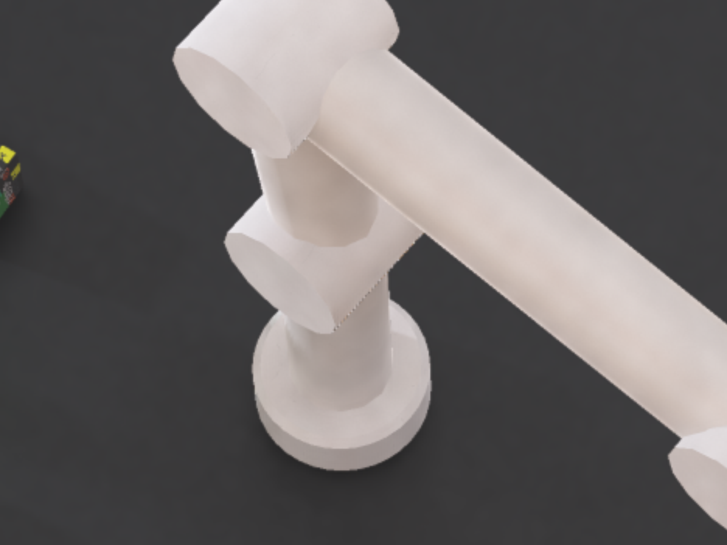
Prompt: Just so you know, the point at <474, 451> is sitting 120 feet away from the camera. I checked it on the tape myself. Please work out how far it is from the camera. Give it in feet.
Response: About 7.3 feet, going by the photo. Is 120 feet a typo?

